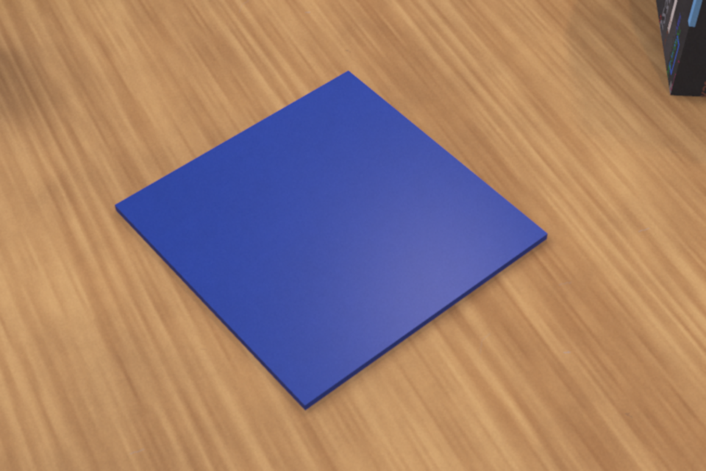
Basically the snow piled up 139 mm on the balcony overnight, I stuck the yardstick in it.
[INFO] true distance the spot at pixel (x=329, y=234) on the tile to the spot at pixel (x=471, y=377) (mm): 72
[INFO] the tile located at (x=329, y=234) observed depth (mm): 418
